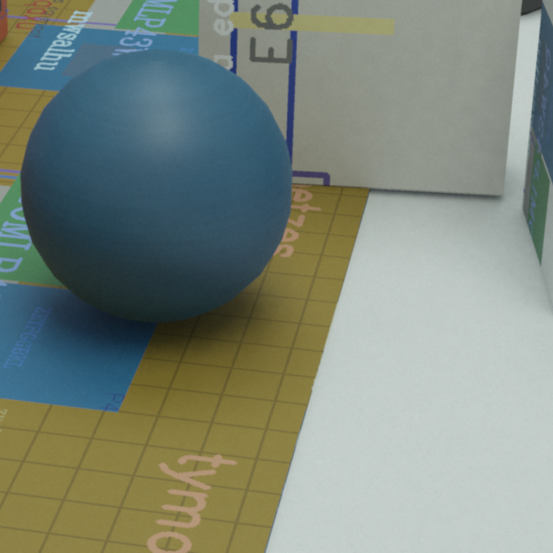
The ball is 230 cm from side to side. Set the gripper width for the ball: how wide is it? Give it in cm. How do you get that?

230 cm can't be right, so I'll go by the picture.
Distance from the camera ≈ 48.4 cm
Edge pixels: (60, 282), (252, 89)
Apparent size = √((252 - 60)² + (282 - 89)²) = 272 px
Focal length ≈ 2020 px
Physical size = distance from the camera · apparent size / focal length = 48.4 · 272 / 2020 = 6.5 cm
